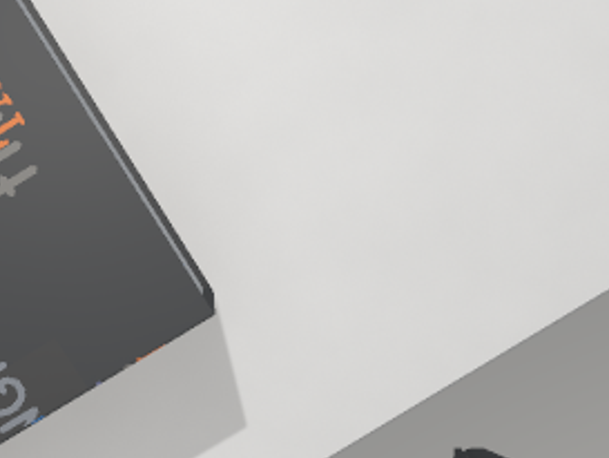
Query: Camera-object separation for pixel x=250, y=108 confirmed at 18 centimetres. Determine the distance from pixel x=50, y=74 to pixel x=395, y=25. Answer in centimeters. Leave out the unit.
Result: 8.9
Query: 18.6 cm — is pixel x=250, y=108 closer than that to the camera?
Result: Yes
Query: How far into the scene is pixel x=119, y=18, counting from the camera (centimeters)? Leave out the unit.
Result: 17.2
